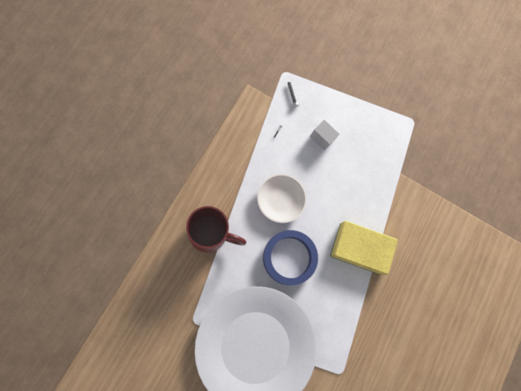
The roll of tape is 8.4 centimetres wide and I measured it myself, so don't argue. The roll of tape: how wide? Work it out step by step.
Real span ≈ 8.4 cm (given)
There's nothing to calculate: the width is 8.4 cm.
